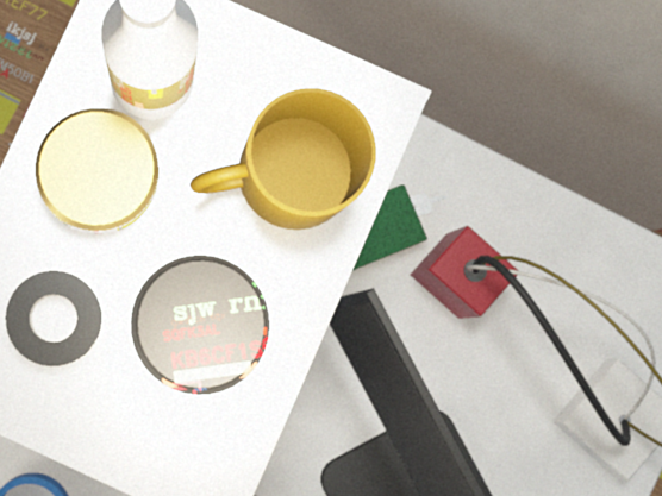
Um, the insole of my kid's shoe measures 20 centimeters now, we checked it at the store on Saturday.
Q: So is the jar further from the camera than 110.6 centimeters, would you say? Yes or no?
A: No
